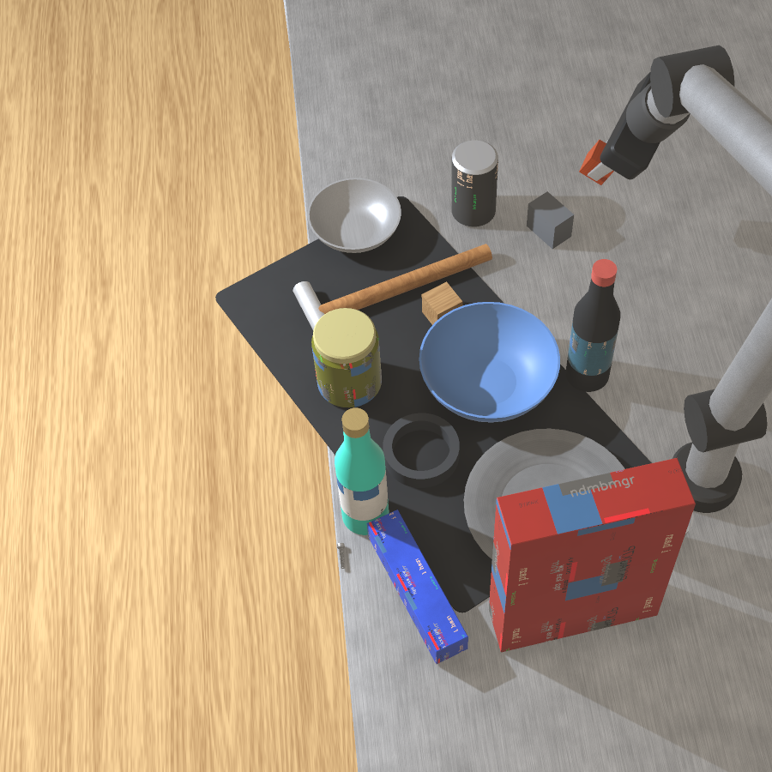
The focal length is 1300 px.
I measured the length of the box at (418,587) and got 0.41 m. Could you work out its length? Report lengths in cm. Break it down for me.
Real size ≈ 41.0 cm (your figure)
Answer: 41.0 cm
